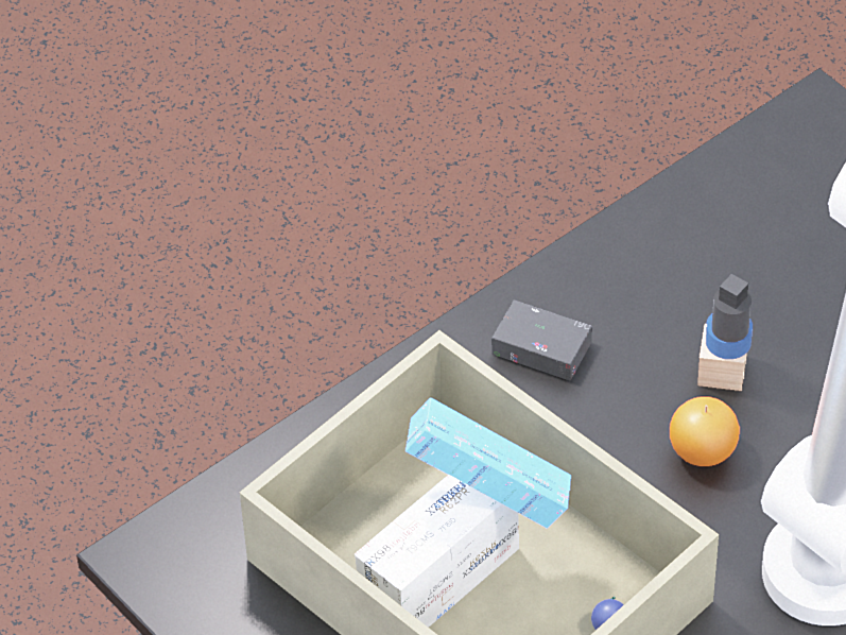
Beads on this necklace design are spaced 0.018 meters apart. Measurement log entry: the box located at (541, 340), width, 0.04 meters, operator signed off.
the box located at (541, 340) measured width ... 0.04 meters
